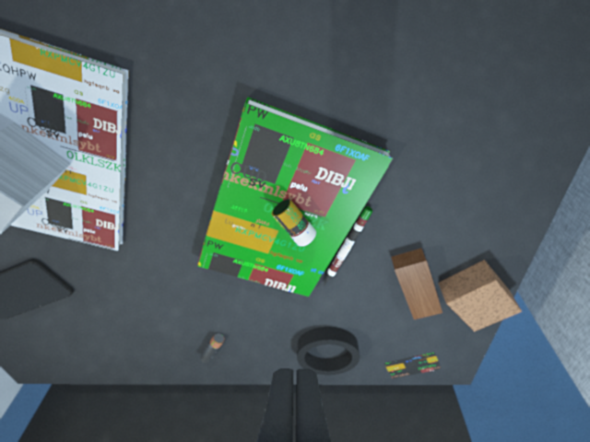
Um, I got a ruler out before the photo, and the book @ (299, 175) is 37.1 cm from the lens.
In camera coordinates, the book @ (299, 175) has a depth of 37.1 cm.
